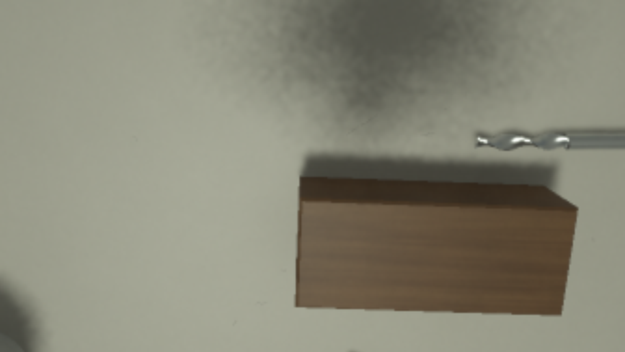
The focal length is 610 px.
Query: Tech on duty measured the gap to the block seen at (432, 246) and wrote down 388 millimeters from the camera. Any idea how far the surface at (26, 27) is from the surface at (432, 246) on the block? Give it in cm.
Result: roughly 30.4 centimetres
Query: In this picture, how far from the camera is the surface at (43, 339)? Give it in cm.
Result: roughly 46.4 centimetres
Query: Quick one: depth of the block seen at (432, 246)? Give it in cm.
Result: 38.8 centimetres
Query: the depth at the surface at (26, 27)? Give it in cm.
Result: roughly 41.1 centimetres
